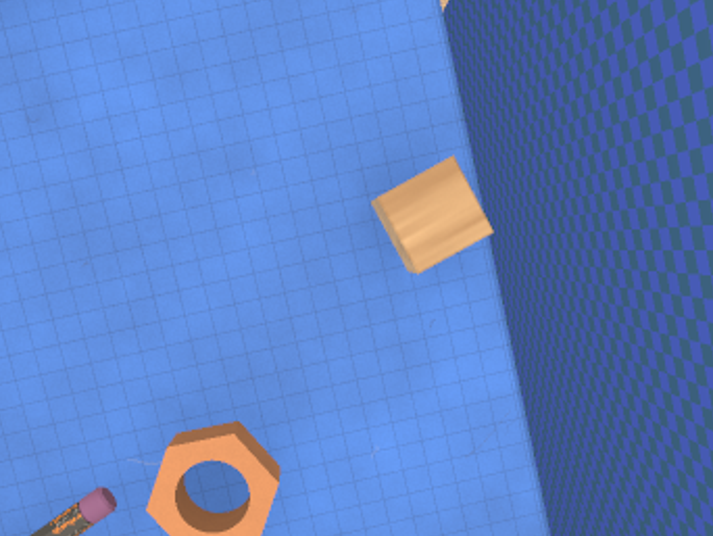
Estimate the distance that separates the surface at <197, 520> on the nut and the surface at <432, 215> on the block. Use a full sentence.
Going straight from the surface at <197, 520> on the nut to the surface at <432, 215> on the block covers 0.128 m.
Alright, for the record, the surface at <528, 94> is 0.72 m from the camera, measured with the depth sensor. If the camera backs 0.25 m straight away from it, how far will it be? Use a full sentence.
Going by the figure you gave, it's 0.97 m.
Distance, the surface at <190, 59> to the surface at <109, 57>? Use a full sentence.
The 3D distance between the surface at <190, 59> and the surface at <109, 57> comes to 0.027 m.
